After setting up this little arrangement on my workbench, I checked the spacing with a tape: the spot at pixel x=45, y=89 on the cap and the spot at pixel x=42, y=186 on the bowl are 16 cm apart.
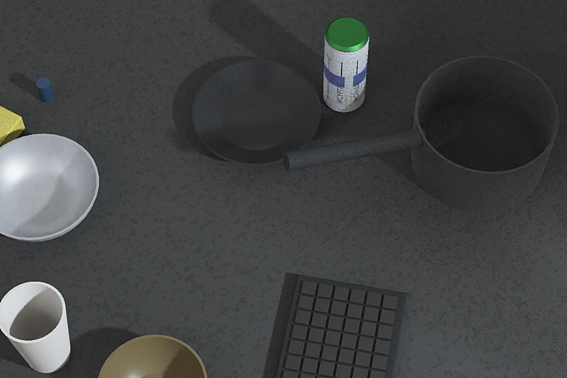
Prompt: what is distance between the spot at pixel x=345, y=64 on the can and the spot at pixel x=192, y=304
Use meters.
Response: 0.41

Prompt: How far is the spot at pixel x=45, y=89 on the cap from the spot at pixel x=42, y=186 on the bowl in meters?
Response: 0.16

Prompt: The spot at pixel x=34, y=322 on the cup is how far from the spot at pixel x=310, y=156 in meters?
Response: 0.44

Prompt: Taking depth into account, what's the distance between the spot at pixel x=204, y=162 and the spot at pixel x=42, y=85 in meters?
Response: 0.28

